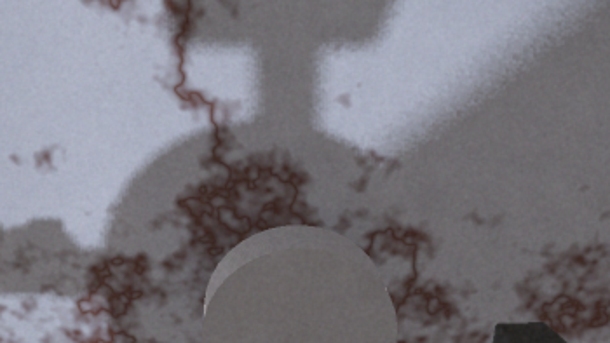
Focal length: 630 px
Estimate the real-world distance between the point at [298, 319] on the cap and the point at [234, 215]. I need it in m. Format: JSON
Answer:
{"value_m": 0.038}
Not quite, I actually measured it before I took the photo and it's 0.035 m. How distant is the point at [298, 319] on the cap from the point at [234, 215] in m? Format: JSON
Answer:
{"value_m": 0.035}
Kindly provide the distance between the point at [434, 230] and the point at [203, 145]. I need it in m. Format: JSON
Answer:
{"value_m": 0.072}
